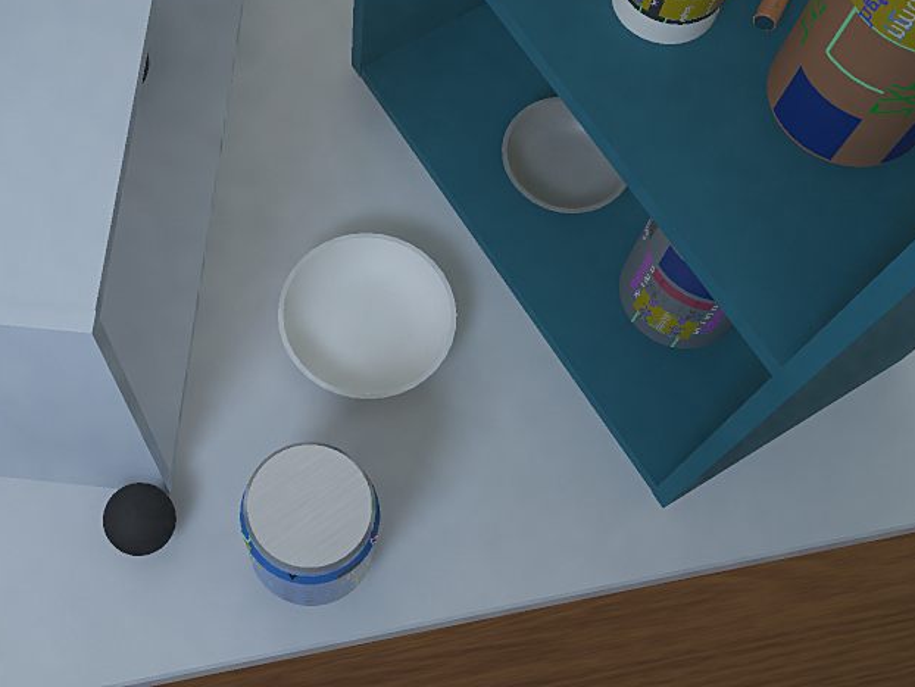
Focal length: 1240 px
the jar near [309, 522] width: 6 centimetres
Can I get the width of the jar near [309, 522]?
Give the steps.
Real size = 6.0 cm (from the question)
Answer: 6.0 cm
